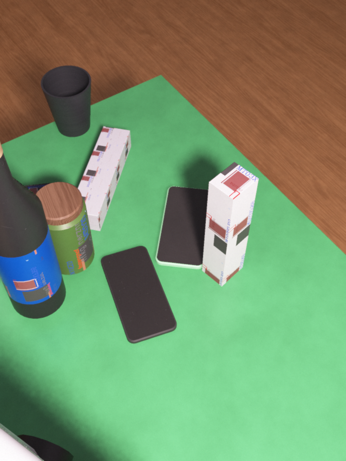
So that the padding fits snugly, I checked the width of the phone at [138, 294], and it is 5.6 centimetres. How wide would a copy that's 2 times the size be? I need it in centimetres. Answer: 11.2 centimetres
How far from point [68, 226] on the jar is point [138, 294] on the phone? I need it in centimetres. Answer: 11.6 centimetres
